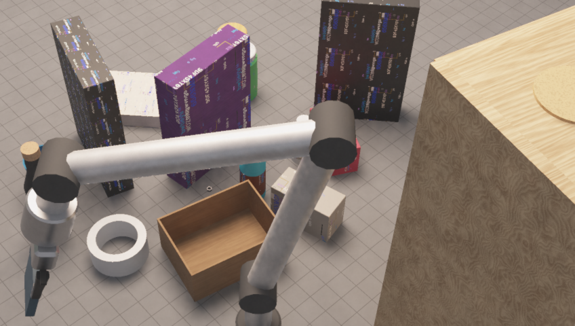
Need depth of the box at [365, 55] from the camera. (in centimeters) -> 156.4 centimeters
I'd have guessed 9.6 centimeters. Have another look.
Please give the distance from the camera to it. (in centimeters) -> 156.4 centimeters
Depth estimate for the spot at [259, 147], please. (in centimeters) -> 97.4 centimeters
